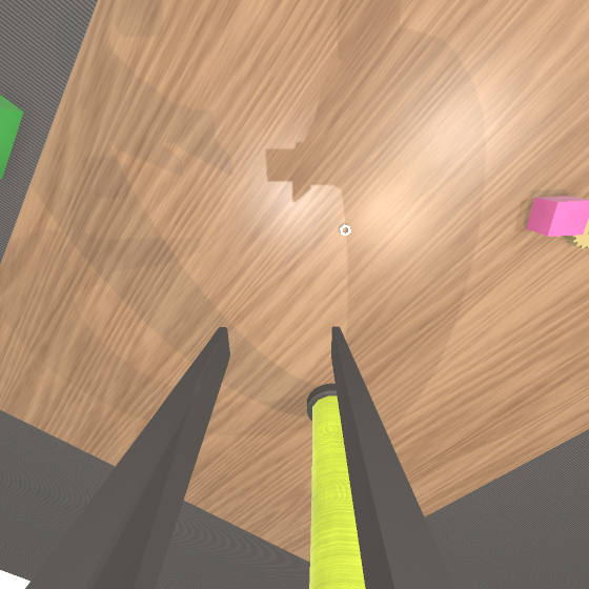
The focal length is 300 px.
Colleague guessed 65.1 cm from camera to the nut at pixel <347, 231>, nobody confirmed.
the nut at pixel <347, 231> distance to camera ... 39.3 cm
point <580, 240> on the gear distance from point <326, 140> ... 33.8 cm
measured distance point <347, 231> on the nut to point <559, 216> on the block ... 23.7 cm
